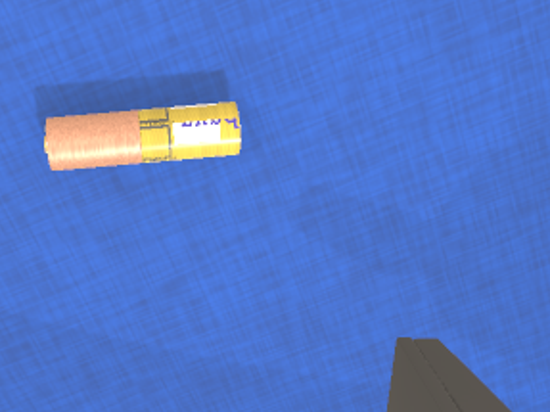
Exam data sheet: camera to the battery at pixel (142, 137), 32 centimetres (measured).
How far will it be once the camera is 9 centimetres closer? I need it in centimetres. 23 centimetres
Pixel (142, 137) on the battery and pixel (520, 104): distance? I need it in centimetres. around 18.3 centimetres
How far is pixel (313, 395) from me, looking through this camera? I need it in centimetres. around 42.3 centimetres
